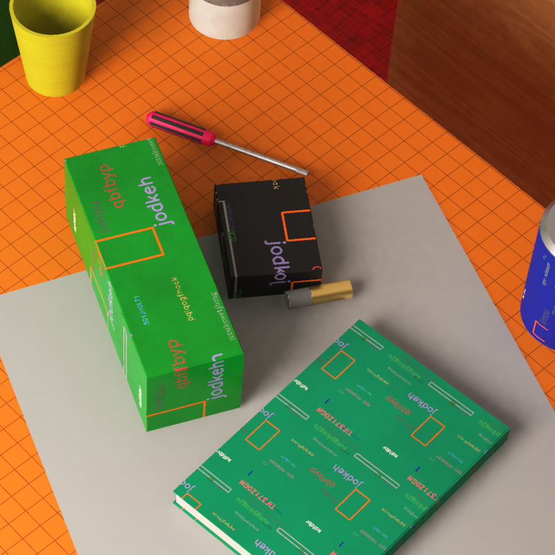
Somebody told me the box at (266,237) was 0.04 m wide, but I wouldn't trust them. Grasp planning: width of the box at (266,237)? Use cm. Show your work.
Depth ≈ 169.1 cm
Edge pixels: (219, 244), (314, 228)
Size in the image = √((314 − 219)² + (244 − 228)²) = 96 px
Focal length ≈ 2220 px
True size = depth × size in the image / focal length = 169.1 × 96 / 2220 = 7.3 cm
